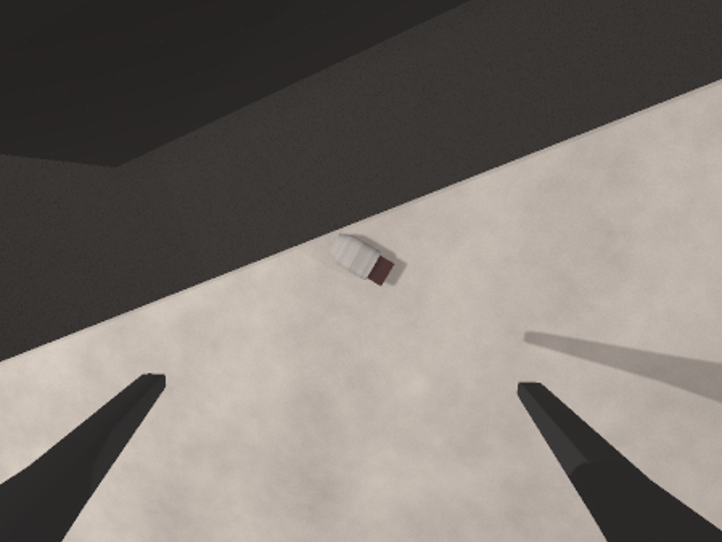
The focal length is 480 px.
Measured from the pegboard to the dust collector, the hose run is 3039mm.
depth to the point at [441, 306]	264mm.
